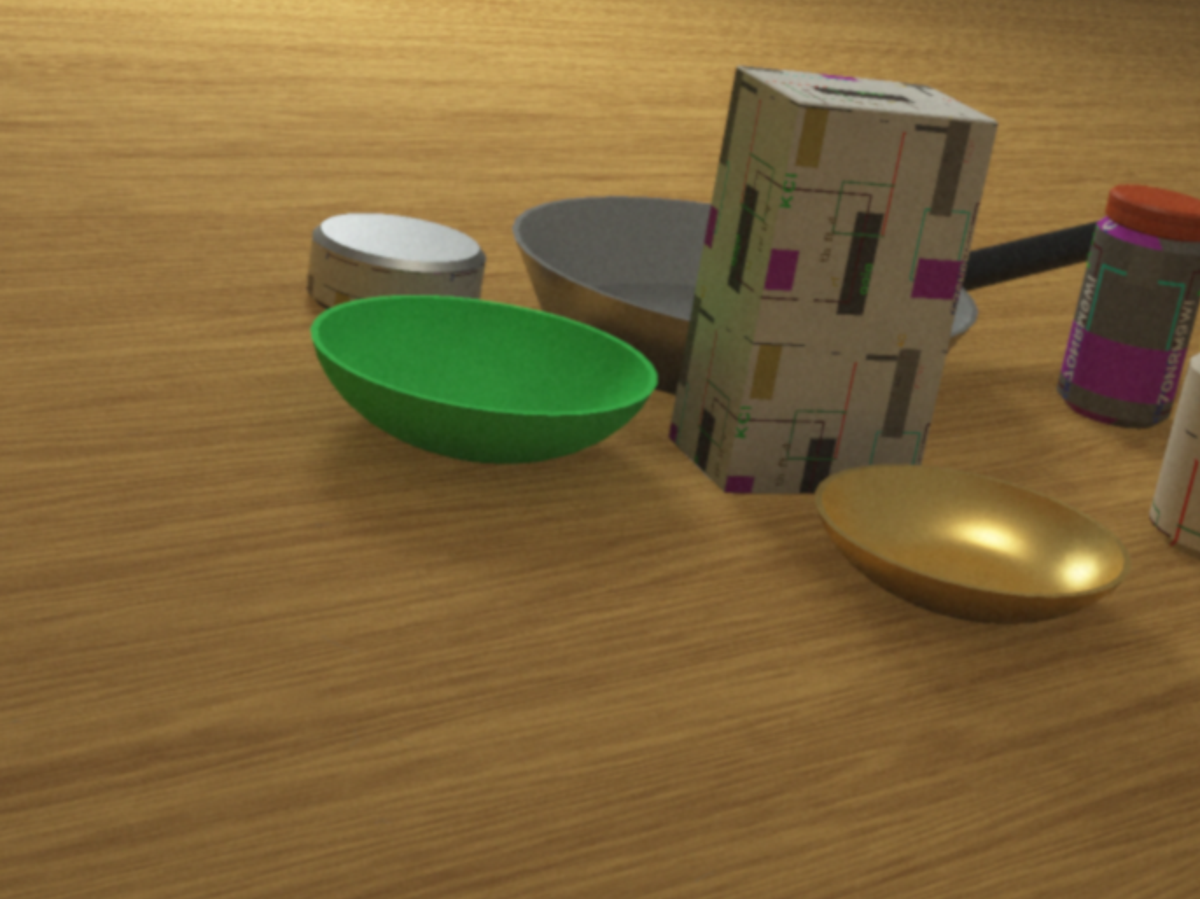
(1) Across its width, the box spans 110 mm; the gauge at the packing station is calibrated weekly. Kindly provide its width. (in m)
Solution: 0.11 meters
